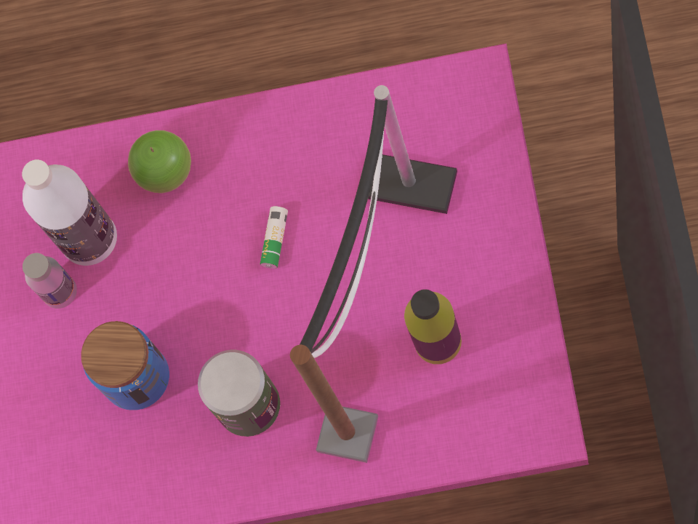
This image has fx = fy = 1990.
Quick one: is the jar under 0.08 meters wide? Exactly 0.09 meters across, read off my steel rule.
no

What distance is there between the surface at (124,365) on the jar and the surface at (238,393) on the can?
around 0.15 meters

